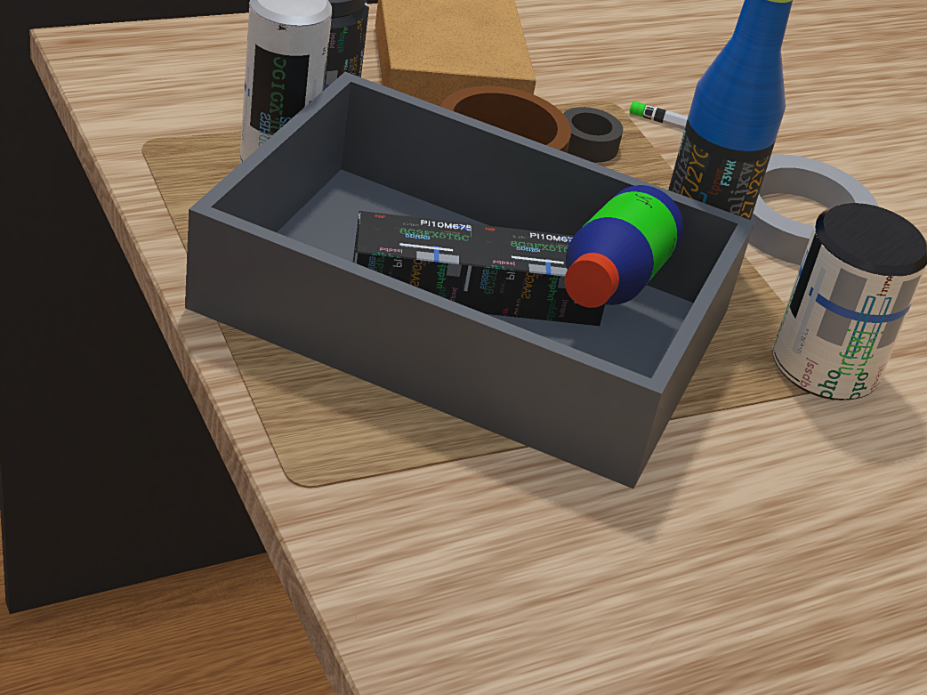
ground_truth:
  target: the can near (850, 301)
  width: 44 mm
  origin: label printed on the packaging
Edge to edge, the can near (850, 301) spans 44 mm.
